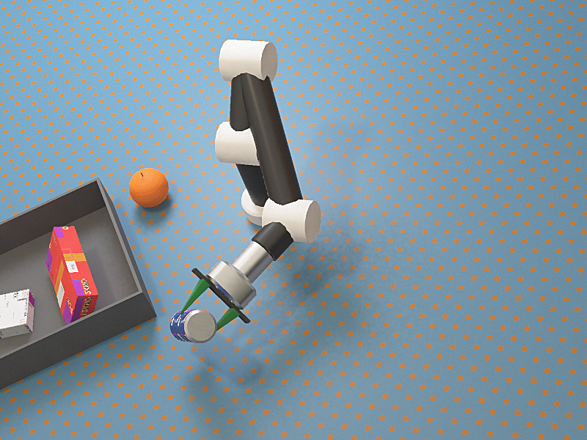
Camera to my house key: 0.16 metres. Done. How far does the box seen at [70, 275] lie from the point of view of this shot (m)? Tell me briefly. Looks like 2.34 metres.
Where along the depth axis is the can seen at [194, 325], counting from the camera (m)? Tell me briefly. Depth: 2.14 metres.
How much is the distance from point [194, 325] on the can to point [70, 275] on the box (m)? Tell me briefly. Roughly 0.31 metres in a straight line.
